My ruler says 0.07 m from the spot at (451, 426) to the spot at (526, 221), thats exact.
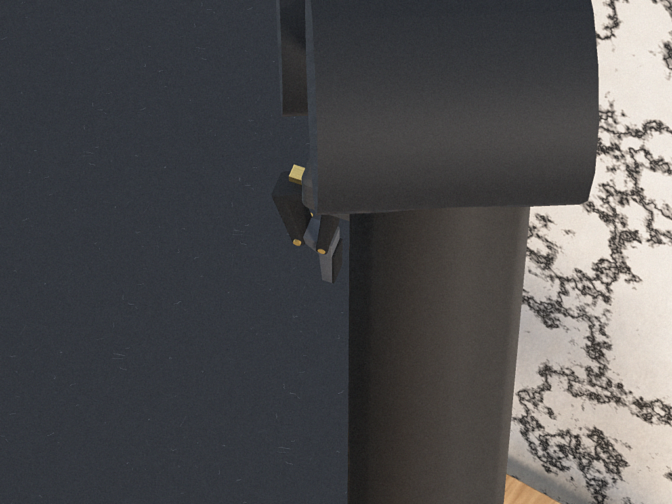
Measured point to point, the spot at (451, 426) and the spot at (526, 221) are 0.07 m apart.
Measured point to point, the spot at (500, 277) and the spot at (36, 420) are 1.32 m apart.
